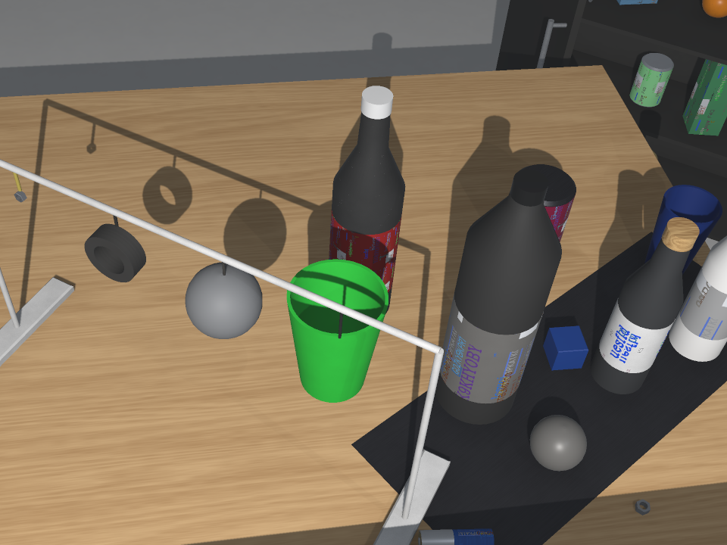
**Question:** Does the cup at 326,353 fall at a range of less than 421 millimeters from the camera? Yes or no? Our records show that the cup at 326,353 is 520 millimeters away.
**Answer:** no

